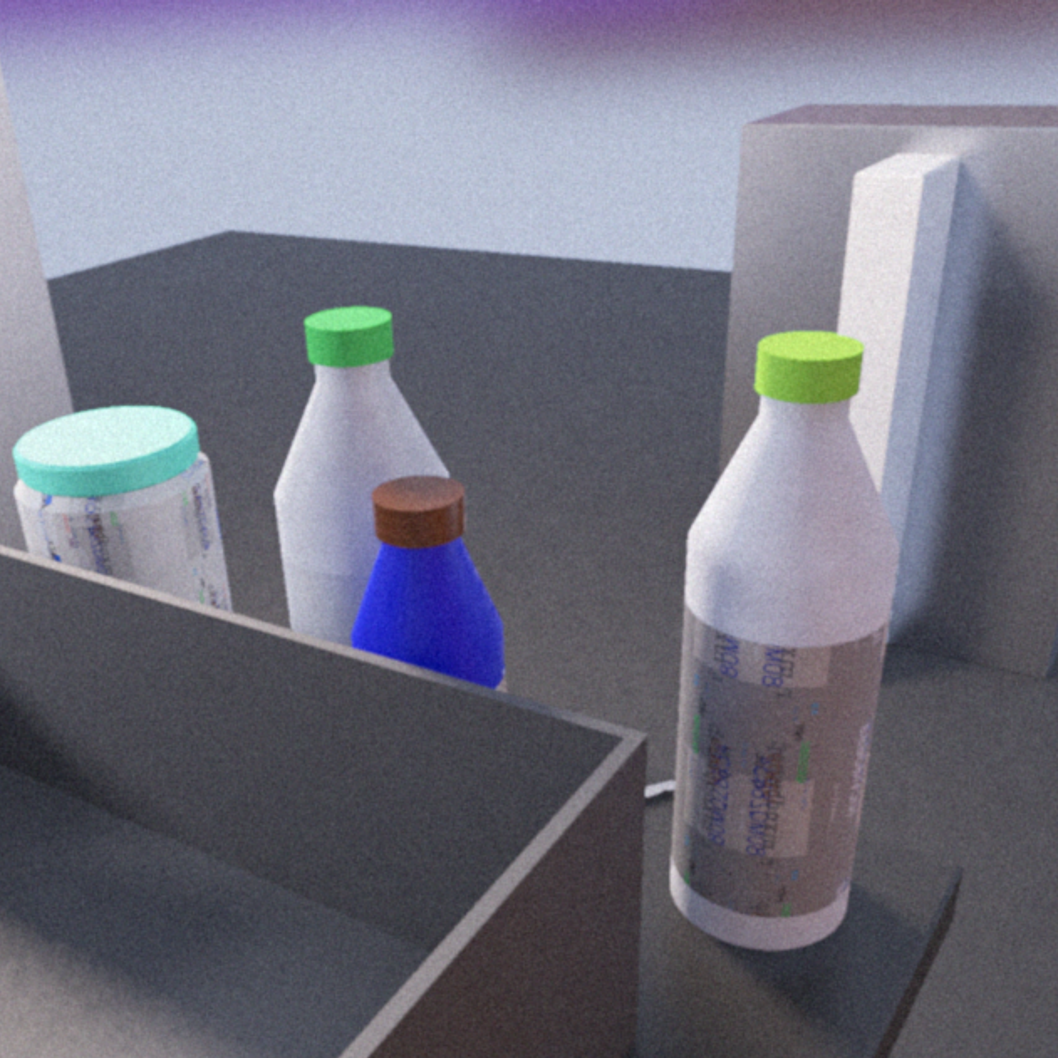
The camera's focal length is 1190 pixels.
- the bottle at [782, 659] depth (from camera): 369 millimeters
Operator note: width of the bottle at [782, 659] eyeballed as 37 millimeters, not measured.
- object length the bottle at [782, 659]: 212 millimeters
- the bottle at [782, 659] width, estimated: 61 millimeters
